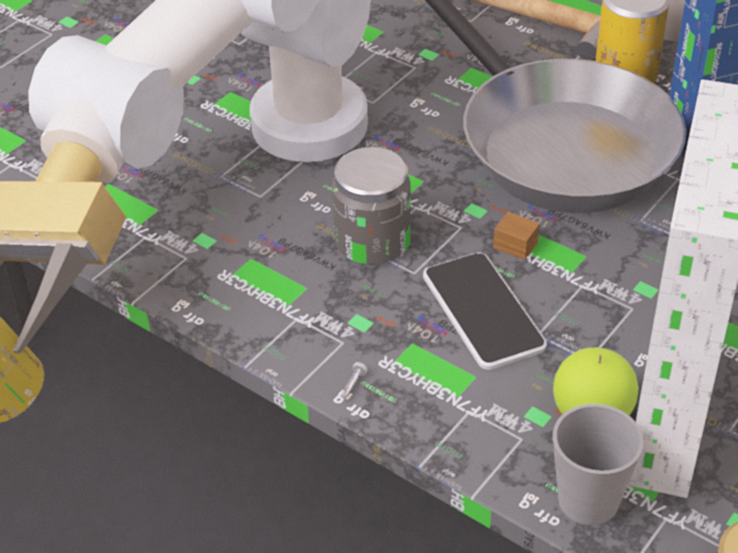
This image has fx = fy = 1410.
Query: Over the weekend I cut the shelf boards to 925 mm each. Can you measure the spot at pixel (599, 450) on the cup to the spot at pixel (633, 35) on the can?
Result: 566 mm
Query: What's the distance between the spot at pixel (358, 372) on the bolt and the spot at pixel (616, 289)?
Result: Roughly 283 mm in a straight line.
